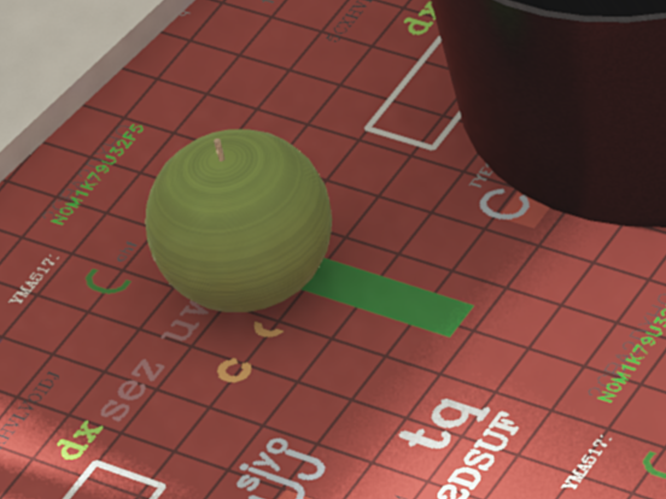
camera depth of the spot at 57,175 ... 2.11m.
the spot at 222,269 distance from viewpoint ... 1.99m.
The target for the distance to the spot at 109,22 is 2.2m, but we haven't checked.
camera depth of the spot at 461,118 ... 2.08m.
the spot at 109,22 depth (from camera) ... 2.15m.
